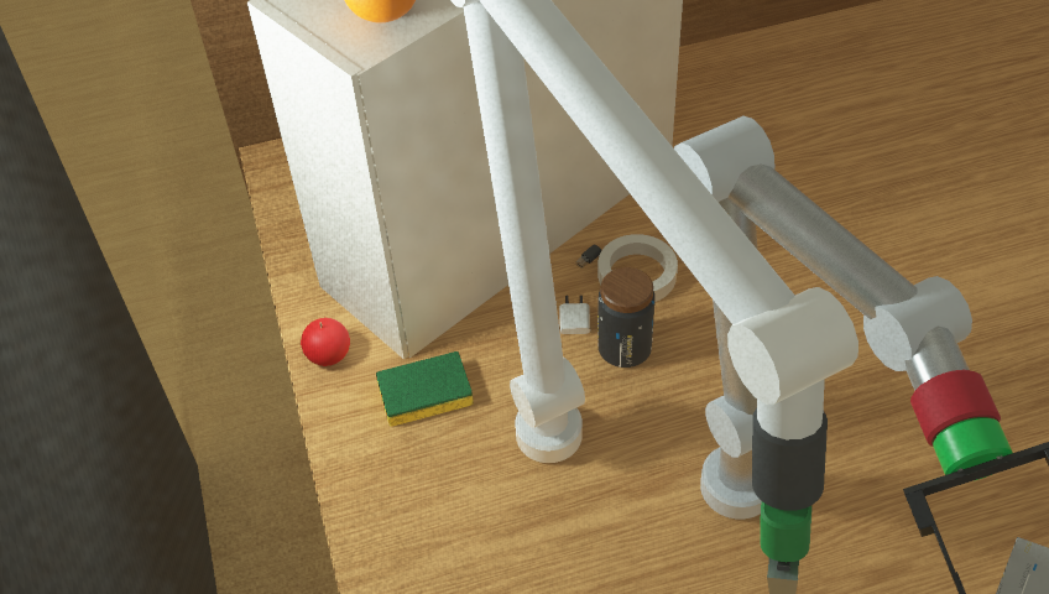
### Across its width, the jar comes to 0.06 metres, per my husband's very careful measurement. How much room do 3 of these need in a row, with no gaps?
That comes to 0.18 metres.

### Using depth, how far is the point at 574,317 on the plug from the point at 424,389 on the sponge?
0.2 metres

